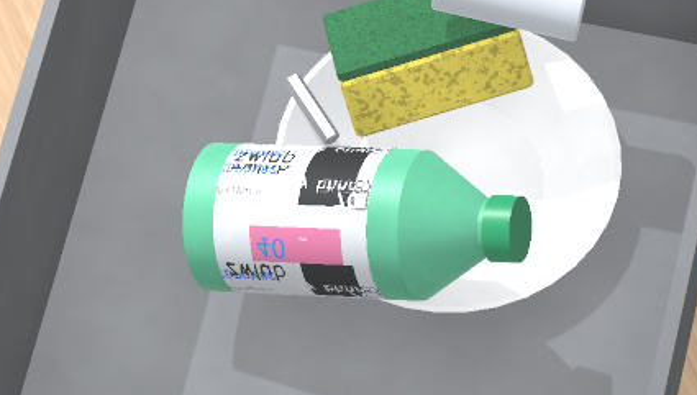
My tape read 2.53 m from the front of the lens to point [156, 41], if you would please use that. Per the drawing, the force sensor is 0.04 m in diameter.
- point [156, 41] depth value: 2.53 m
